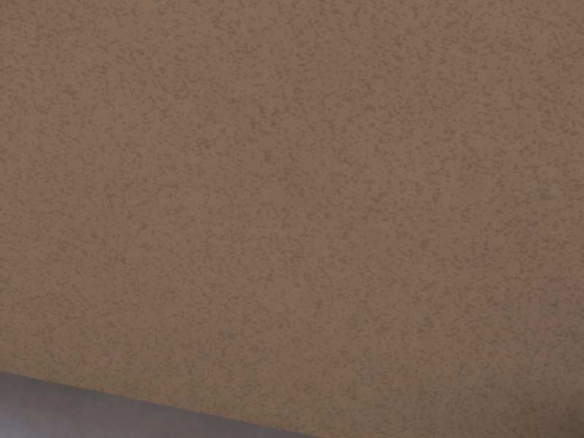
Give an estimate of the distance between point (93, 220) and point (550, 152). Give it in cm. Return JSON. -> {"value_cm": 16.6}
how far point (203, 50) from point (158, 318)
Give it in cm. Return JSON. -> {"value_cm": 13}
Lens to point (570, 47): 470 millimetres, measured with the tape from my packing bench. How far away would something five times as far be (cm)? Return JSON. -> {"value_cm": 235}
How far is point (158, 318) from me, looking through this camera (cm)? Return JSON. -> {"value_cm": 59.6}
